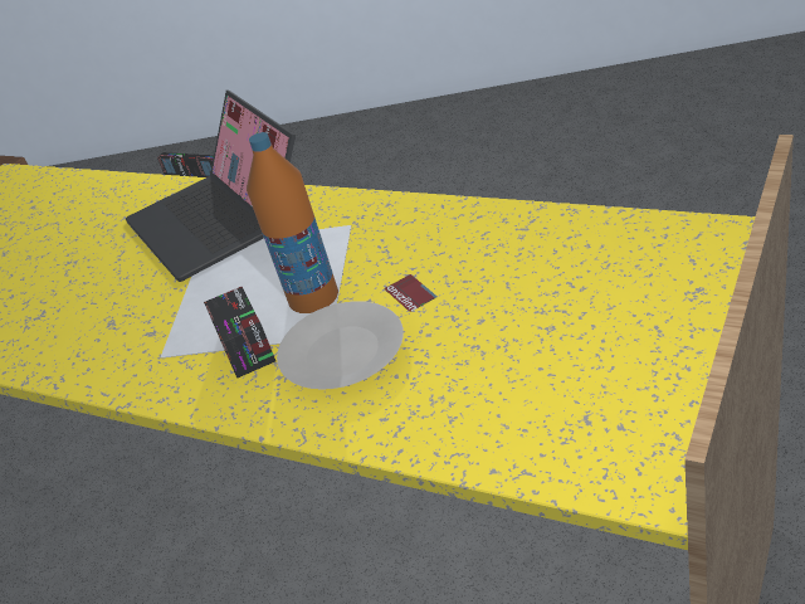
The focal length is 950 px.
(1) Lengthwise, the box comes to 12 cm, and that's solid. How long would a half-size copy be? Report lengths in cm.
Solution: 6 cm
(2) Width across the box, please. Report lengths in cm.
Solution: About 6 cm
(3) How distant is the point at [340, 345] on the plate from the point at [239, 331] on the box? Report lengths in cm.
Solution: About 14 cm
